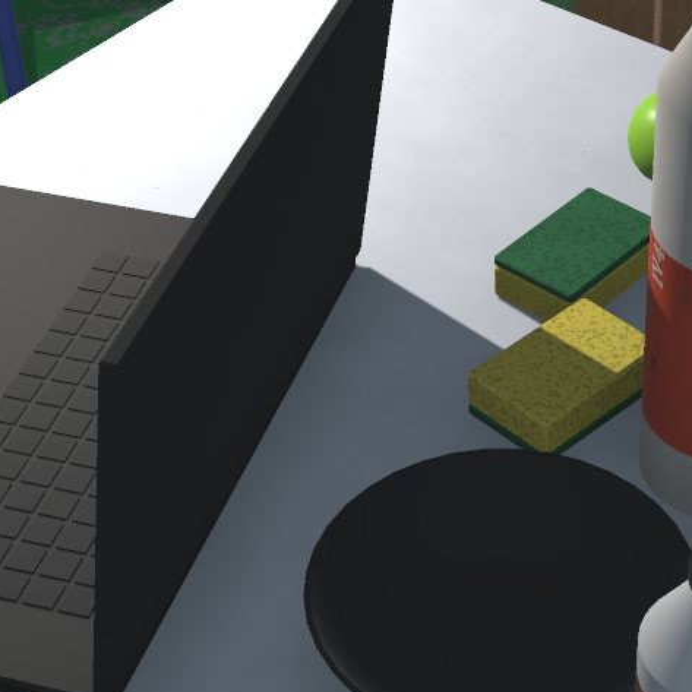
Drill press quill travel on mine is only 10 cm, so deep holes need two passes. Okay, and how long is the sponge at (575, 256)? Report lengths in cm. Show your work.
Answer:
Depth: about 117.9 cm
Opposite edges: (516, 305), (642, 212)
Size in the image = sqrt((642 - 516)^2 + (305 - 212)^2) = 157 px
Focal length: about 2070 px
Actual size = depth * size in the image / focal length = 117.9 * 157 / 2070 = 8.9 cm
